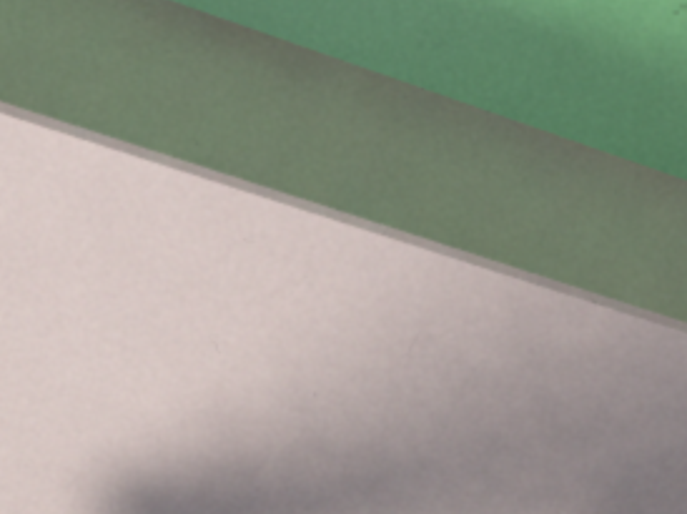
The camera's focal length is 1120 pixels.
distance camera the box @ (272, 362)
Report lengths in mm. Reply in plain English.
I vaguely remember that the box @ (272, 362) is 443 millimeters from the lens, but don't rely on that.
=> The depth is 126 millimeters.
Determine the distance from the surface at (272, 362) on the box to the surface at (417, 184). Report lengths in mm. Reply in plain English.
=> It's about 26 millimeters.
